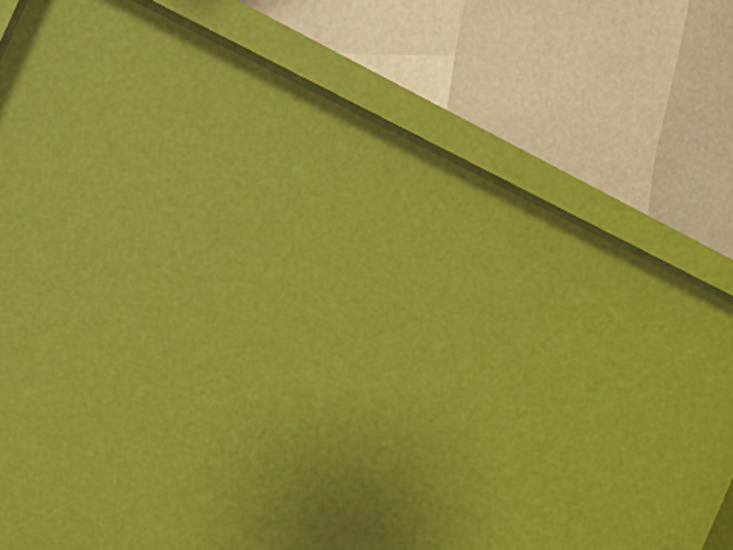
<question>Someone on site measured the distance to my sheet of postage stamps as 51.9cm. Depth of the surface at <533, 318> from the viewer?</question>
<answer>16.5cm</answer>
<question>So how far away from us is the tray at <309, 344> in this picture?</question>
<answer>15.5cm</answer>
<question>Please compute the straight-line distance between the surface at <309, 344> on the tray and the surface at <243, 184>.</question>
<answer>2.8cm</answer>
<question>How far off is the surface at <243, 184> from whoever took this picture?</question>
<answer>15cm</answer>
